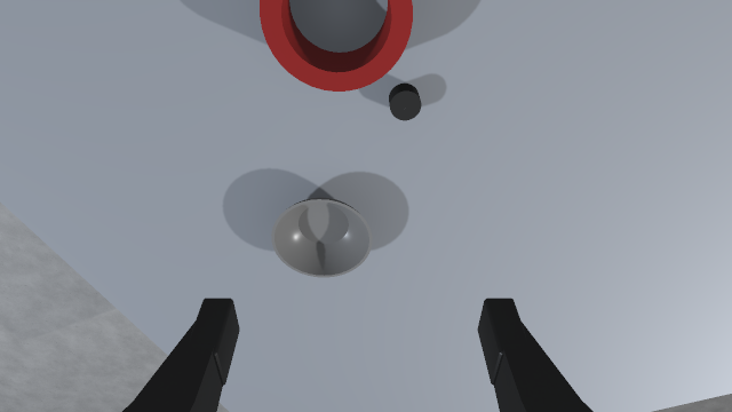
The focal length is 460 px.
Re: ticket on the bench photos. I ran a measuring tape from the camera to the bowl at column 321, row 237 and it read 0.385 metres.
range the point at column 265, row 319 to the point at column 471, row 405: 0.266 metres
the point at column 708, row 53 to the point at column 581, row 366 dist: 0.334 metres
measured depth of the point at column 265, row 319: 0.447 metres
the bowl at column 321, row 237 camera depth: 0.385 metres
